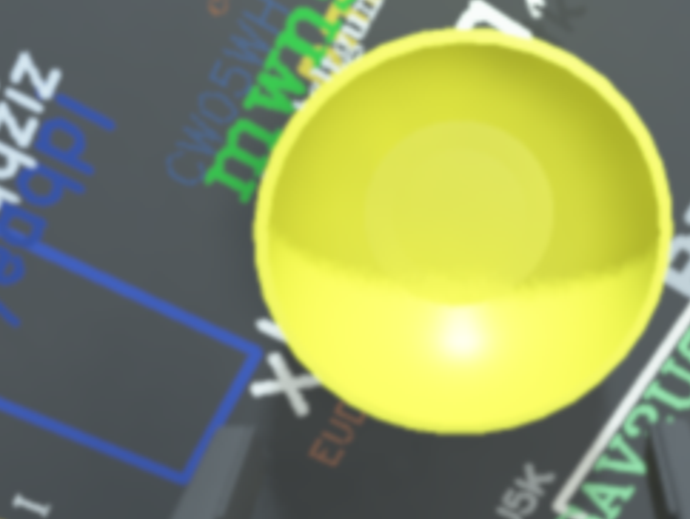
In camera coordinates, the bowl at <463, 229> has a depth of 9 inches.
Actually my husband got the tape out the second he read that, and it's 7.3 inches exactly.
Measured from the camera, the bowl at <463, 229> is 7.3 inches away.
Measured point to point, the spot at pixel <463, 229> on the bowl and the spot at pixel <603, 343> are 1.8 inches apart.
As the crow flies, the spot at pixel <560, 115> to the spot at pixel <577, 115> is 0.2 inches.
